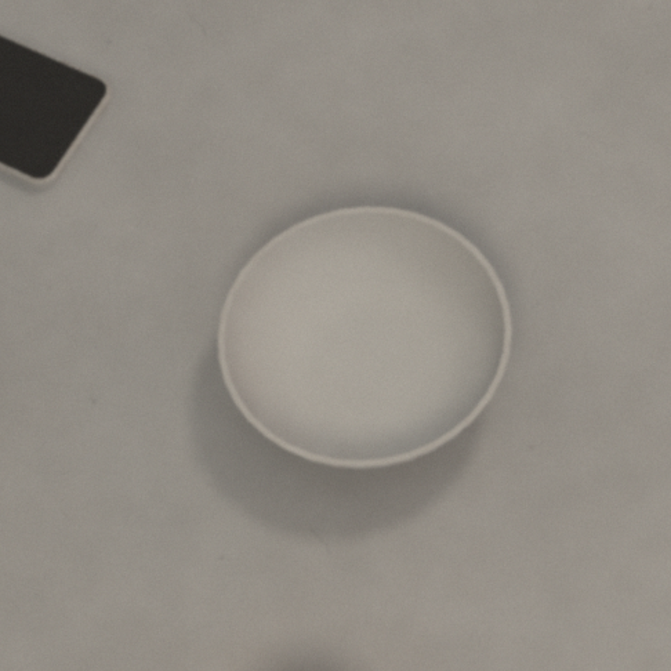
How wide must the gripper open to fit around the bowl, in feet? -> 0.4 feet.
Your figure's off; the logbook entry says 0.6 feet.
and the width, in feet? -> 0.6 feet.
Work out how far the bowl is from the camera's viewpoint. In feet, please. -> 5.5 feet.
